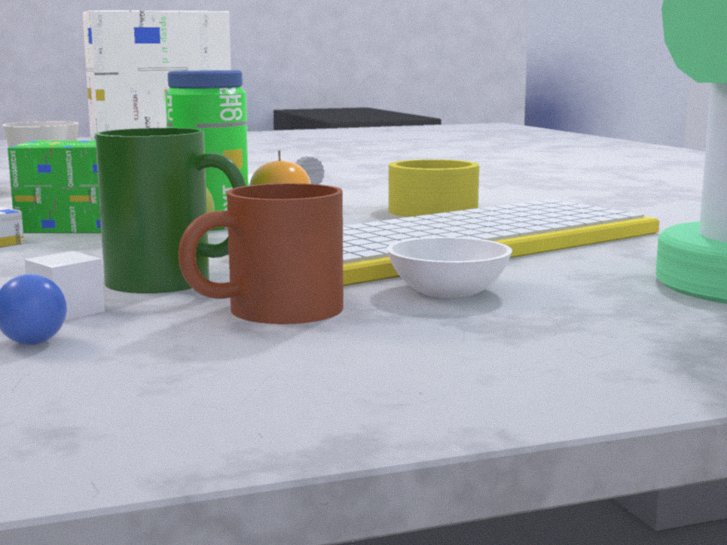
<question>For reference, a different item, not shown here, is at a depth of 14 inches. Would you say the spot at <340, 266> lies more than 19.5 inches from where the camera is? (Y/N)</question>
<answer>Y</answer>
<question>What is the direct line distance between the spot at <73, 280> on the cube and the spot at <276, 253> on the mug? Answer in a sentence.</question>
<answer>The Euclidean distance from the spot at <73, 280> on the cube to the spot at <276, 253> on the mug measures 5.1 inches.</answer>
